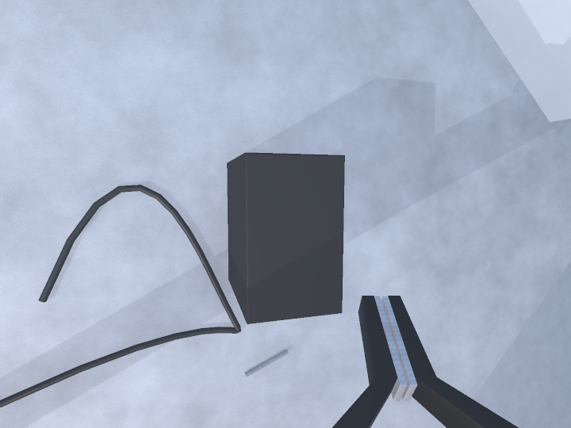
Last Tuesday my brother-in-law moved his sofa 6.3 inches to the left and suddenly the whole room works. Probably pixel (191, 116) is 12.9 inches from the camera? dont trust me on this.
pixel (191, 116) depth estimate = 10.4 inches
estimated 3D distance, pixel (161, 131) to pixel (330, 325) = 9 inches
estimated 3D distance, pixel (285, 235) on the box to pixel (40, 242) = 7.4 inches
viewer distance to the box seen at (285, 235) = 7.7 inches
